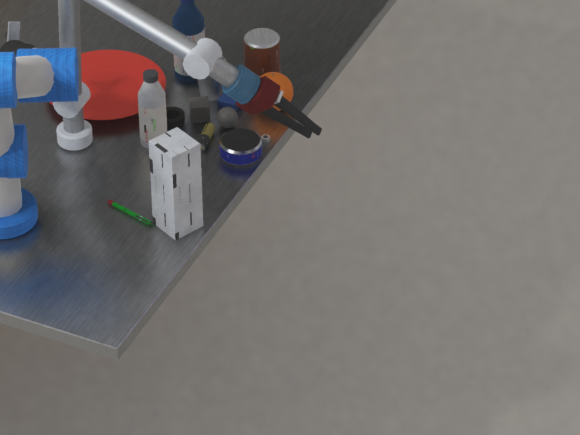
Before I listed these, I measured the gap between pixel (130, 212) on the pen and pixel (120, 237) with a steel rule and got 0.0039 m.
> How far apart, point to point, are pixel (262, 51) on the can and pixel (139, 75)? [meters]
0.28 m
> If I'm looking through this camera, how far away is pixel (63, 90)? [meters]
4.1 m
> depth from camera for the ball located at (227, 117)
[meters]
4.44 m
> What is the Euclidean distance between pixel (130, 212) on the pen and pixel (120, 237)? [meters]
It looks closer to 0.07 m, so I'd double-check that 0.0039 m.
